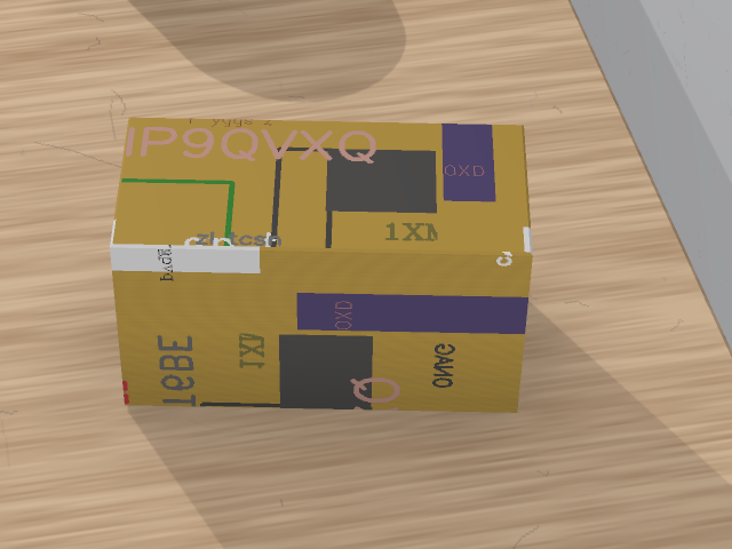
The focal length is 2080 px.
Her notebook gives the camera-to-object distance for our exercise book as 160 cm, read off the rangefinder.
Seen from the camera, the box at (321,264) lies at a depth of 63 cm.
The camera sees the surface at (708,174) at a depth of 84 cm.
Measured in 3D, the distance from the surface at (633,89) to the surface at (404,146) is 29 cm.
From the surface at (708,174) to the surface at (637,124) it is 9 cm.
